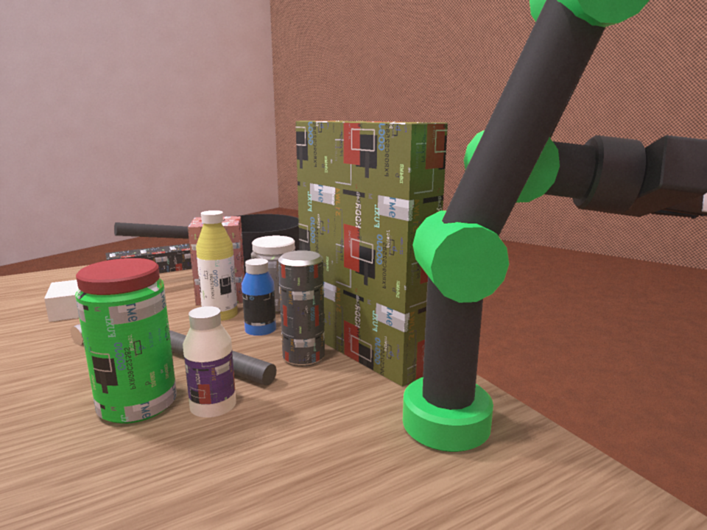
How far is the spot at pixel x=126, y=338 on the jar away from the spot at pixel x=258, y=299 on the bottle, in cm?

22.5cm

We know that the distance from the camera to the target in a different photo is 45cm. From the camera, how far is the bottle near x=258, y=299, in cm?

66.2cm

